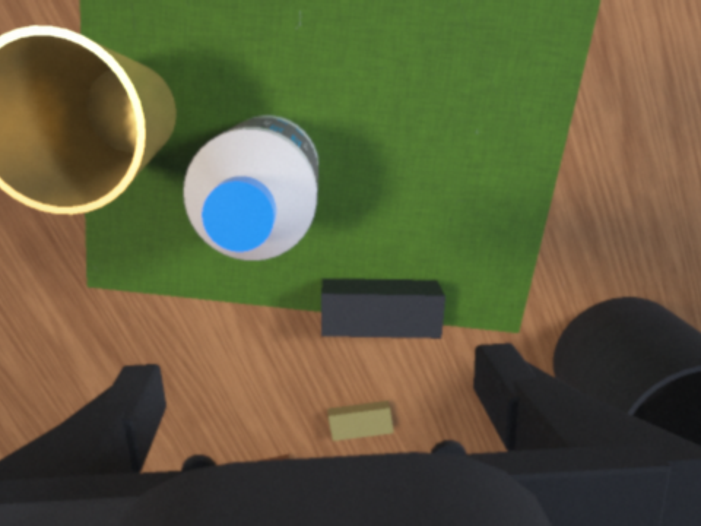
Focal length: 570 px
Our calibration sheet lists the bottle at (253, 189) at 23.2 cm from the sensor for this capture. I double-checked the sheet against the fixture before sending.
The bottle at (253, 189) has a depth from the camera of 23.2 cm.
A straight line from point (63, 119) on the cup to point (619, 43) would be 33 cm long.
